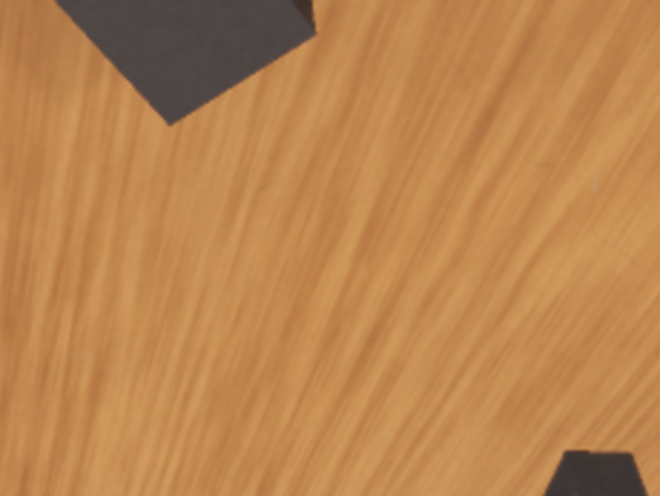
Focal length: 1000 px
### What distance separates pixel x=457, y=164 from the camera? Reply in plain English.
Along the camera's viewing axis, pixel x=457, y=164 is 26.2 centimetres out.

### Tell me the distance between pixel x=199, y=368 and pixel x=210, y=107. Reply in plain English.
Taking depth into account, pixel x=199, y=368 and pixel x=210, y=107 are 9.6 centimetres apart.

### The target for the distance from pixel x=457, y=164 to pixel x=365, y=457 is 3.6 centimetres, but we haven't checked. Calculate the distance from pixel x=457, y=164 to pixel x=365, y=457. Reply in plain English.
Pixel x=457, y=164 and pixel x=365, y=457 are 12.3 centimetres apart.

